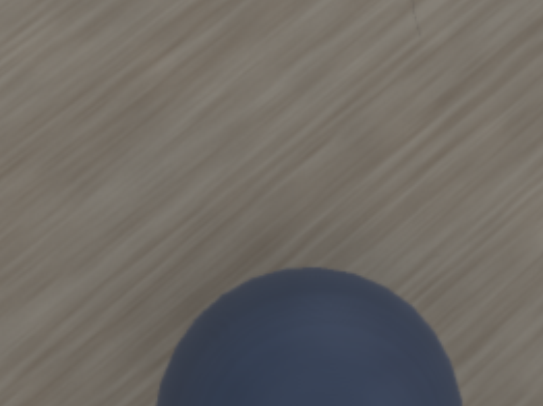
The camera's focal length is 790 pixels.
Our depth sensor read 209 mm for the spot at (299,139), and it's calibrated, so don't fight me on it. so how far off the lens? 209 mm
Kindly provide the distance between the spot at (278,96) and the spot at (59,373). 90 mm
